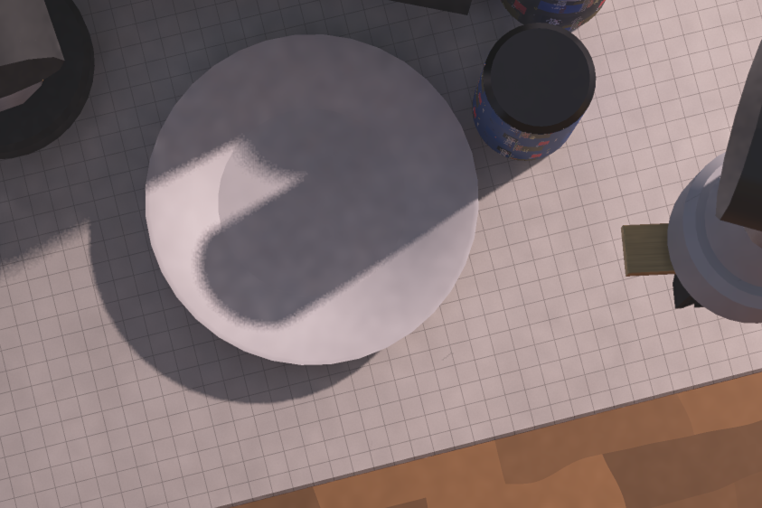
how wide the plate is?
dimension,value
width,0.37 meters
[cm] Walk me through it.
Physical span ≈ 37.0 cm (given)
There's nothing to calculate: the width is 37.0 cm.
